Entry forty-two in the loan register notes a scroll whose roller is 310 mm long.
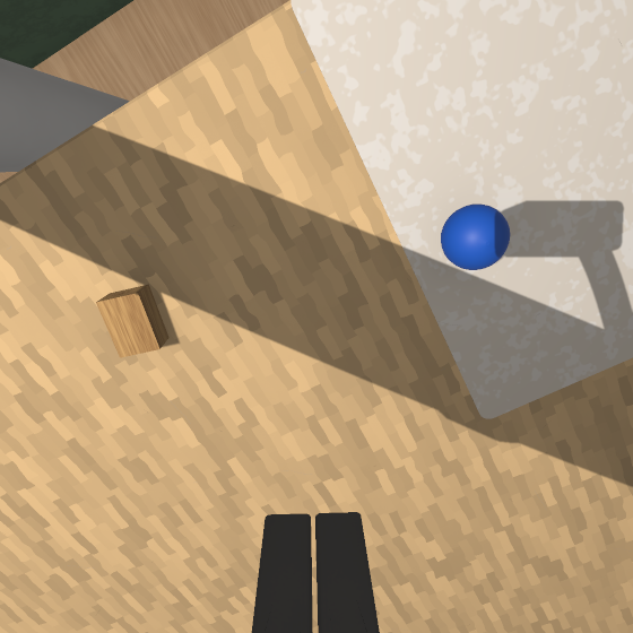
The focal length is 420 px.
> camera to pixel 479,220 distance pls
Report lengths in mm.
238 mm
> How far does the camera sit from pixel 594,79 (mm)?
246 mm
